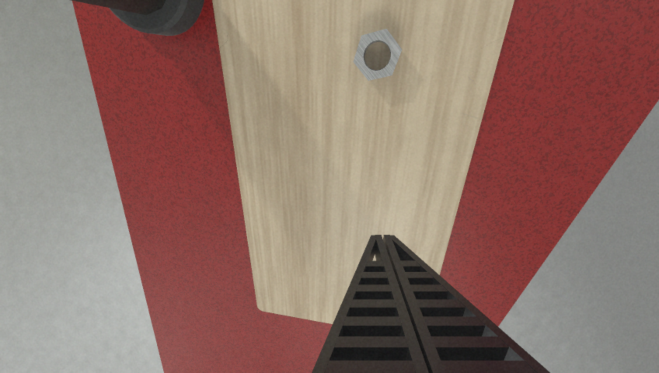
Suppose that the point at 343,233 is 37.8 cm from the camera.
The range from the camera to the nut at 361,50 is 25.4 cm.
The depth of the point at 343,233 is 37.8 cm.
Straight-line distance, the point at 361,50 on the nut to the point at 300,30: 7.4 cm.
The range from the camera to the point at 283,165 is 34.9 cm.
